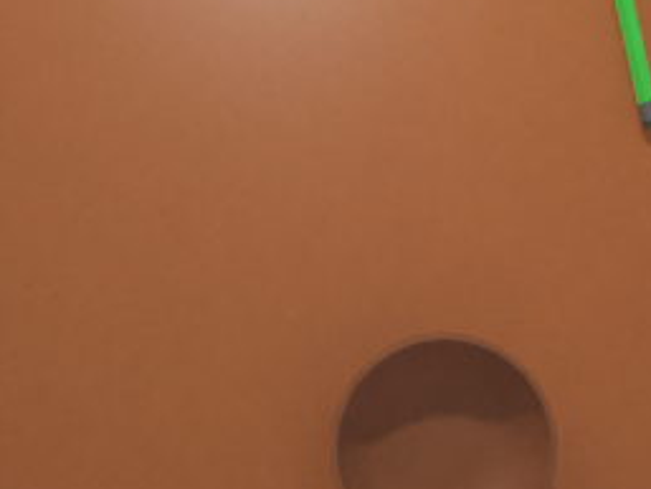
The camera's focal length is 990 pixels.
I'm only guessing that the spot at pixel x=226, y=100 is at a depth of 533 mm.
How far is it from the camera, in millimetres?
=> 479
